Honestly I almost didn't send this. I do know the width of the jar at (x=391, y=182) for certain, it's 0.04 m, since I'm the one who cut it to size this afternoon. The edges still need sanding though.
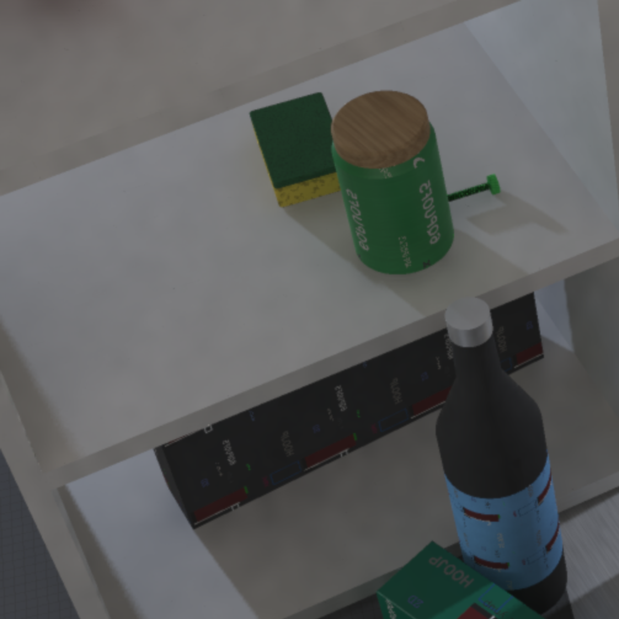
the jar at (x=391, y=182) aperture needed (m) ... 0.04
